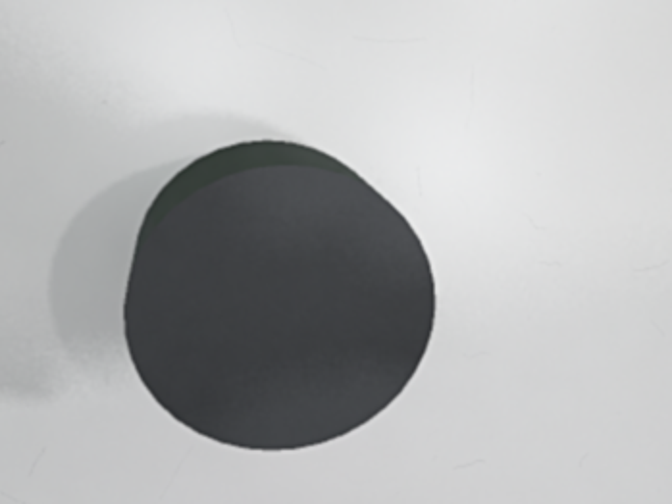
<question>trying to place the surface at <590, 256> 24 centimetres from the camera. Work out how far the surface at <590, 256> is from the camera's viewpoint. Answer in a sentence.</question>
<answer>The surface at <590, 256> is at a depth of 15.9 centimetres.</answer>
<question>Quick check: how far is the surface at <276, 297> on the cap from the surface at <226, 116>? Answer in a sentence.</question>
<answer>The Euclidean distance from the surface at <276, 297> on the cap to the surface at <226, 116> measures 3.8 centimetres.</answer>
